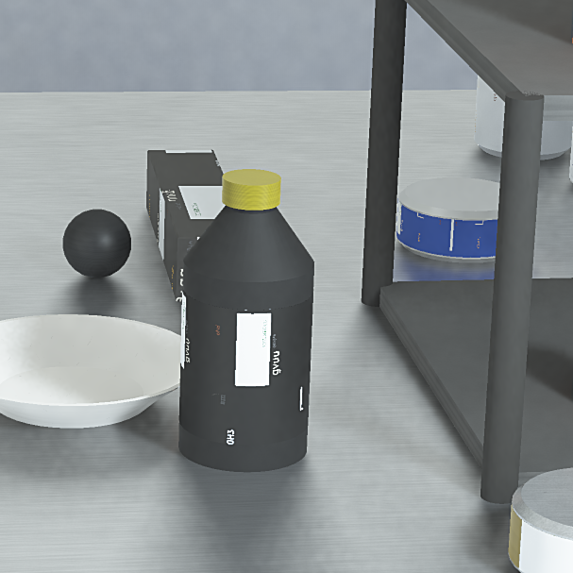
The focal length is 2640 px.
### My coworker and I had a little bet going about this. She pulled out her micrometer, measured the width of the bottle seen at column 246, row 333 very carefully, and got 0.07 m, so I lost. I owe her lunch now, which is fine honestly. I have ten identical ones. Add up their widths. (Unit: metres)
0.7 m.

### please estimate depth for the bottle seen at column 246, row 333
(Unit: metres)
1.4 m.

